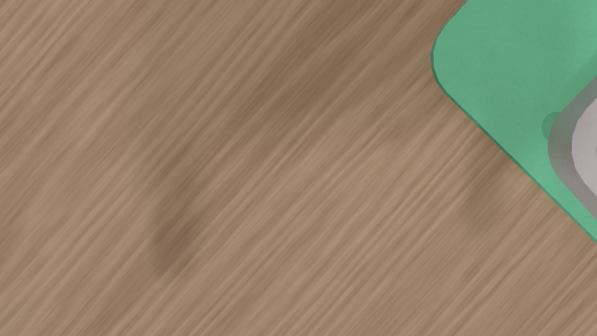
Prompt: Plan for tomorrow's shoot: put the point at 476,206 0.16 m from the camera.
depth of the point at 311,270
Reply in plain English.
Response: The camera depth at the point at 311,270 is 0.124 m.

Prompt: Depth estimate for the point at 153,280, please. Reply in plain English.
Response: In camera coordinates, the point at 153,280 has a depth of 0.121 m.

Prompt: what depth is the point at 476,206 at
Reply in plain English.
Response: The z-distance from the camera to the point at 476,206 is 0.126 m.

